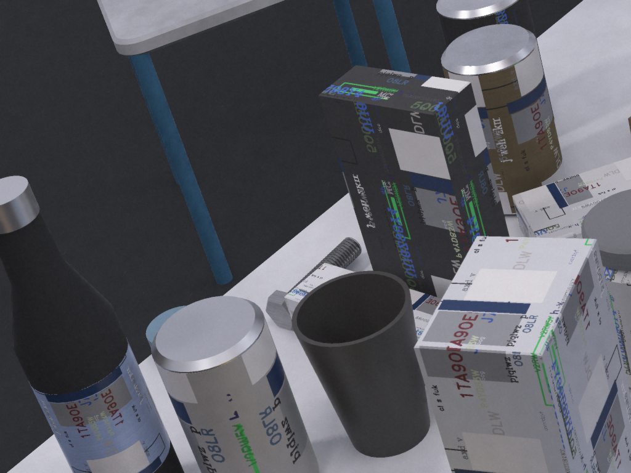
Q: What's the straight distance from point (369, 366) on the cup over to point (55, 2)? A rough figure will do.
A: about 3.09 m
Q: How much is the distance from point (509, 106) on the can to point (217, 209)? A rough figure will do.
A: about 1.72 m
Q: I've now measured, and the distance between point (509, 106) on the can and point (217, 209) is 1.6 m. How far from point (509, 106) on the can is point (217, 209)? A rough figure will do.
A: 1.6 m
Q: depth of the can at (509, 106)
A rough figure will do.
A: about 0.95 m
